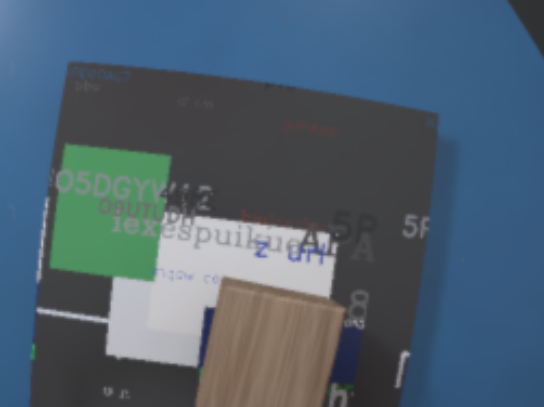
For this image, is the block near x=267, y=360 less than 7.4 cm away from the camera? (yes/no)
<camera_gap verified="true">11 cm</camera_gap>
No.
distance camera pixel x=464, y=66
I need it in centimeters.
About 14.9 cm.
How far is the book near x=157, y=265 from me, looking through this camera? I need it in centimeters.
About 12.9 cm.
